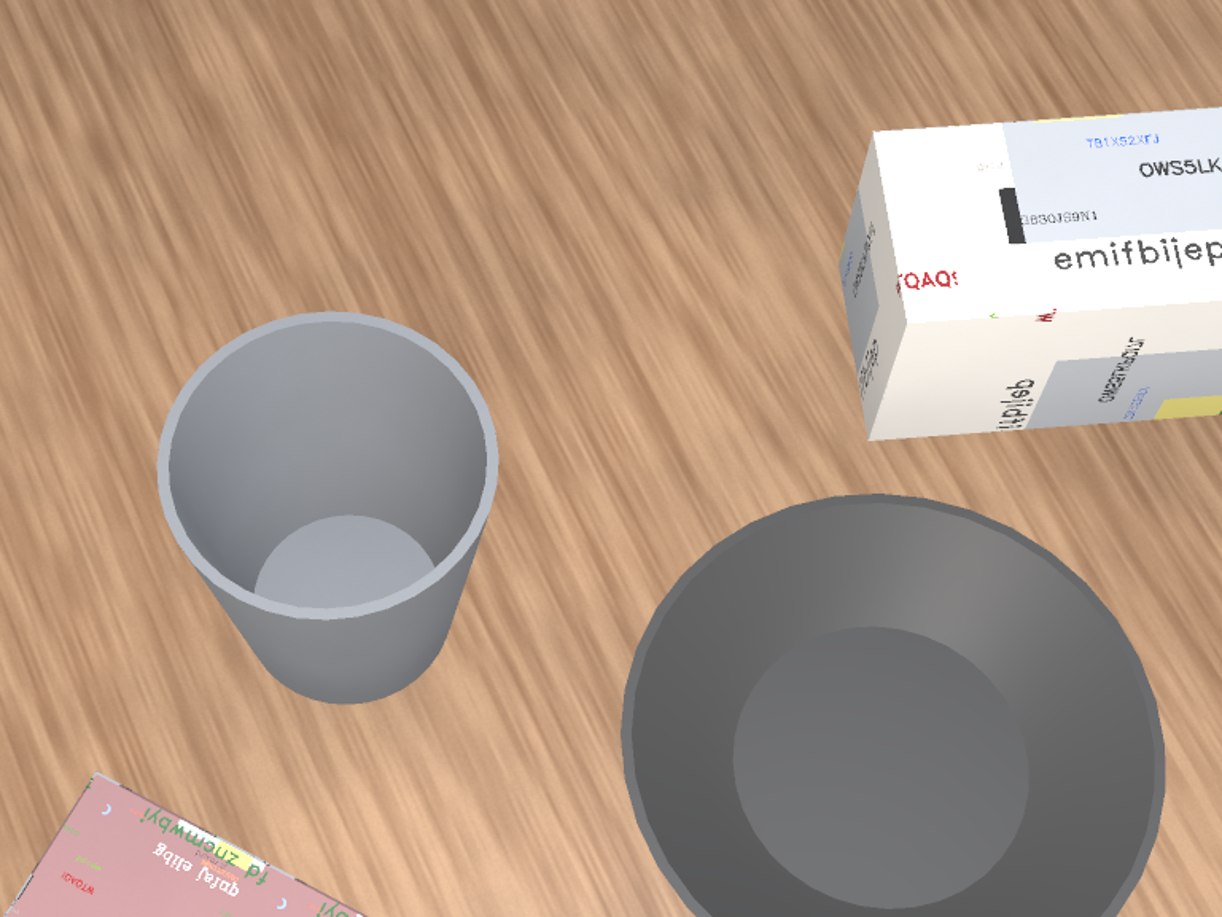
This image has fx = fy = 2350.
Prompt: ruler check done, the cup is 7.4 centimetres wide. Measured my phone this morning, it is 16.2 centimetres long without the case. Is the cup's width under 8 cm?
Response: Yep

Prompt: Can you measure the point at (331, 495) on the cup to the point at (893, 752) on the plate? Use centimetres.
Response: 15.3 cm

